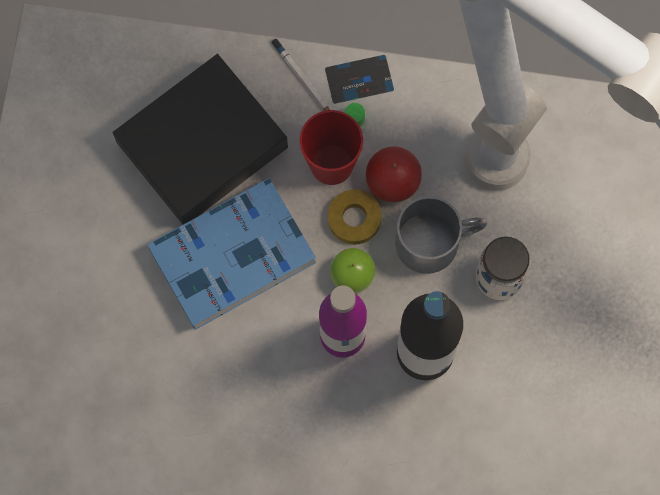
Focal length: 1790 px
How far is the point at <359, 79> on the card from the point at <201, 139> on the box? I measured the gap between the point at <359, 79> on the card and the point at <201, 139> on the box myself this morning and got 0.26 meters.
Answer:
Straight line: 0.26 meters.
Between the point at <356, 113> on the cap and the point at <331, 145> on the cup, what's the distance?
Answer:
It comes to 0.06 meters.
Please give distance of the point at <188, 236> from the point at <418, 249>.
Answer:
It comes to 0.33 meters.
